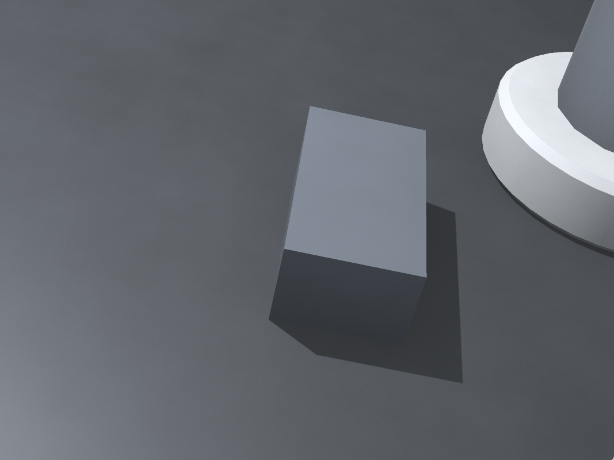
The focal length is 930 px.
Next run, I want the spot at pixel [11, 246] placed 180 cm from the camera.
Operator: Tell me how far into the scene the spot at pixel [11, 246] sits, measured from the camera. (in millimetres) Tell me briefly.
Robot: Looks like 358 millimeters.
